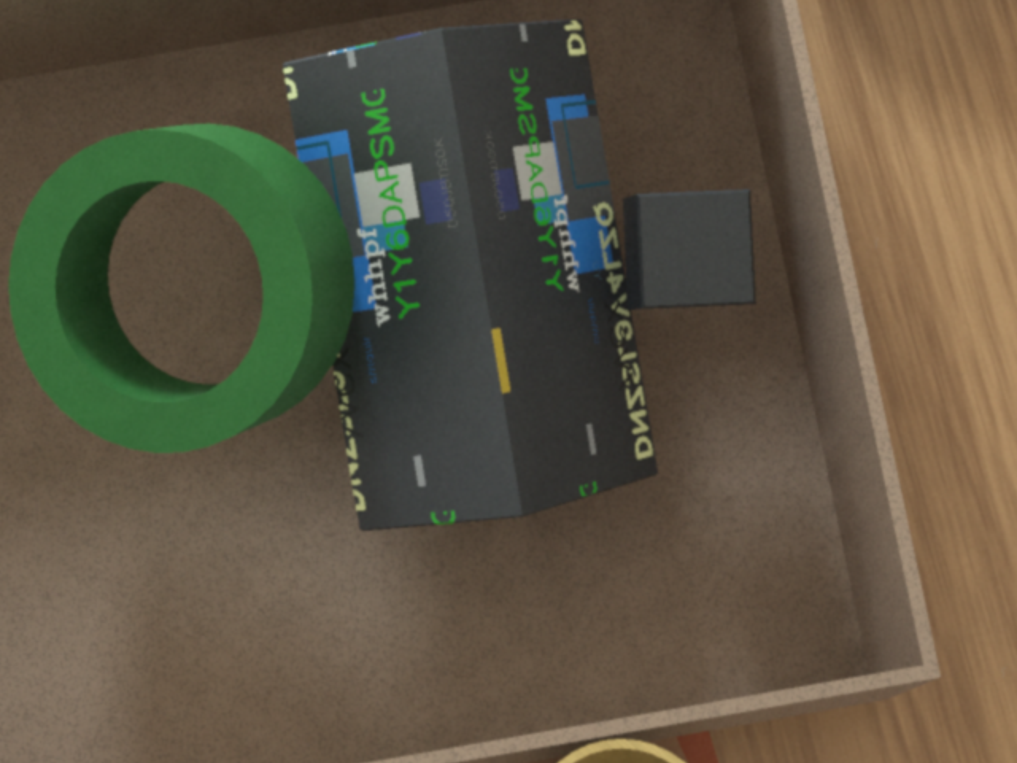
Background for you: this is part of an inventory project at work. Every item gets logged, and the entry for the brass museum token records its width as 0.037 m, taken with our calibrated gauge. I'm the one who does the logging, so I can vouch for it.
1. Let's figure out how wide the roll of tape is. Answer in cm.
11.9cm
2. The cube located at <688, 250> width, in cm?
4.5cm
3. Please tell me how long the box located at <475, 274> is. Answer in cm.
16.8cm
